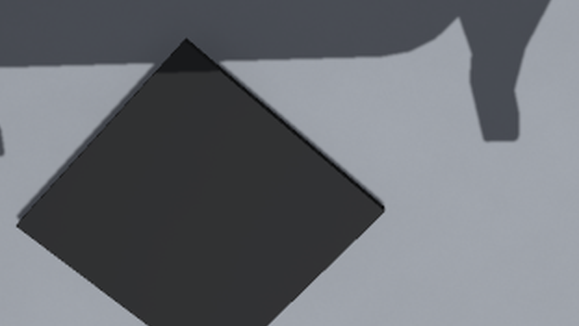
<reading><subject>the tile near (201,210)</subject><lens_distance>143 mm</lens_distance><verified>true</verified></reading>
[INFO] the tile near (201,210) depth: 143 mm
